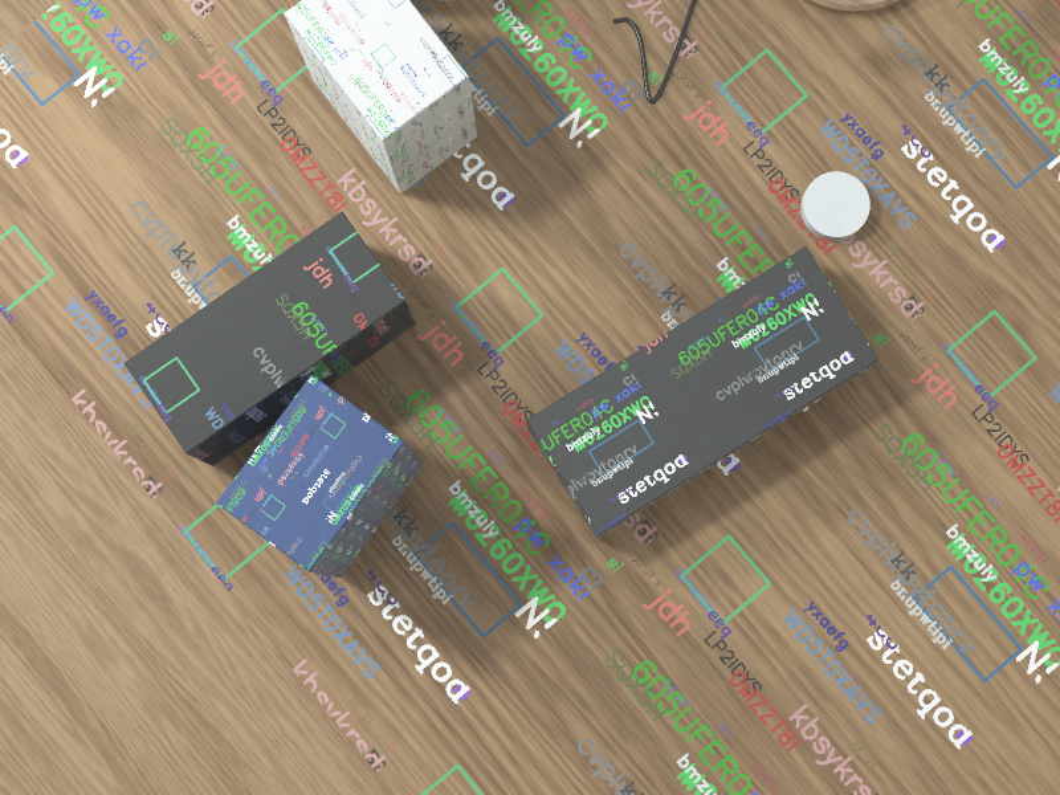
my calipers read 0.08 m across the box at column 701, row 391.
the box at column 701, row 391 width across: 0.08 m
